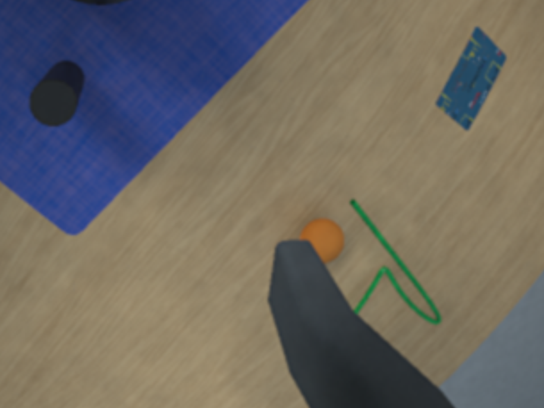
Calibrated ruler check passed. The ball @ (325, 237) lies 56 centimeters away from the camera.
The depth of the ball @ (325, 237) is 56 centimeters.
